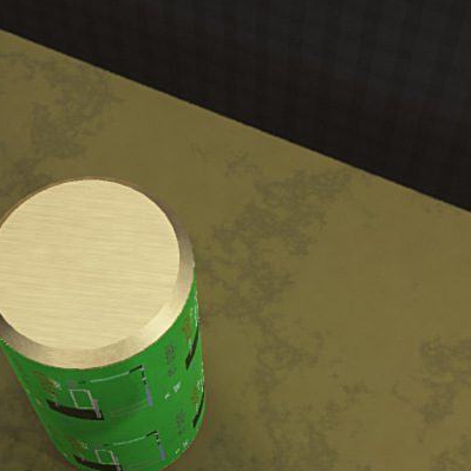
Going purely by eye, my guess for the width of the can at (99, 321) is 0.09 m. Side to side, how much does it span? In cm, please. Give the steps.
Distance ≈ 29.3 cm
Endpoints: (16, 374), (194, 279)
Size in pixels = √((194 − 16)² + (374 − 279)²) = 202 px
Focal length ≈ 960 px
Actual size = distance × size in pixels ÷ focal length = 29.3 × 202 ÷ 960 = 6.2 cm
